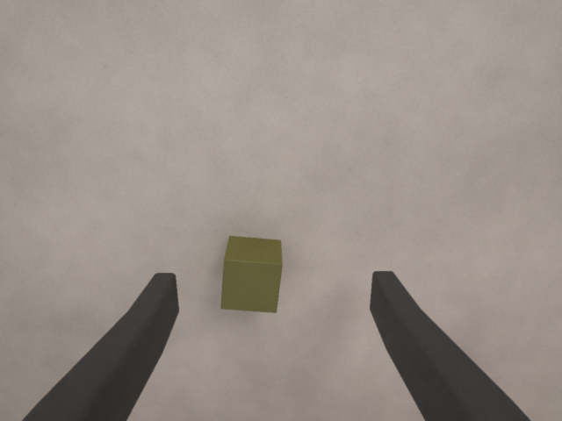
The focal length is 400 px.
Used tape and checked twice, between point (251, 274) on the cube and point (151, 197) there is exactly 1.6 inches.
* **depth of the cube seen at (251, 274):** 4.7 inches.
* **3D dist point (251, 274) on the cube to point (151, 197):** 1.6 inches.
